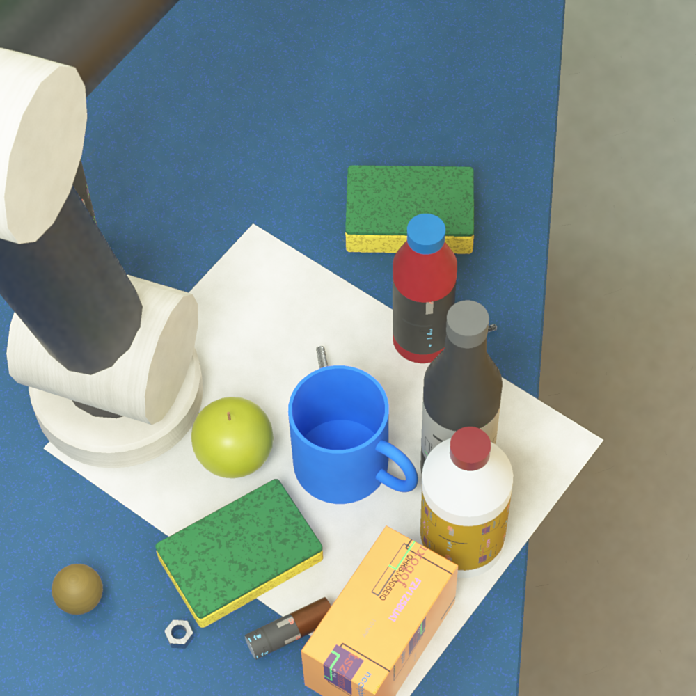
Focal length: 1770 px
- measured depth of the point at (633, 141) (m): 2.66
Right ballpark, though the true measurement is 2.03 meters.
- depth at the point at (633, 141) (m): 2.03
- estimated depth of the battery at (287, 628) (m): 1.04
